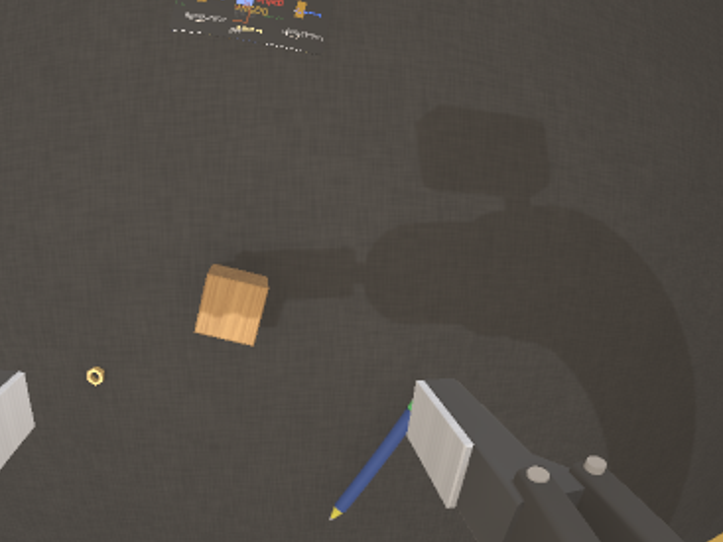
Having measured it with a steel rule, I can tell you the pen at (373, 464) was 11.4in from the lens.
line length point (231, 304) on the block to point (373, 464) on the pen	6.1in.
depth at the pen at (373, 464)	11.4in.
